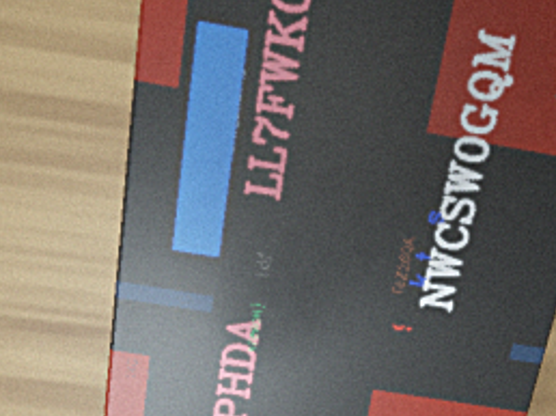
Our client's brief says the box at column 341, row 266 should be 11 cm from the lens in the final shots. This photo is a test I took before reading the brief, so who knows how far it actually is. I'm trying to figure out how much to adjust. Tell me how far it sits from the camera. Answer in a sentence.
I'd estimate 12.6 cm.
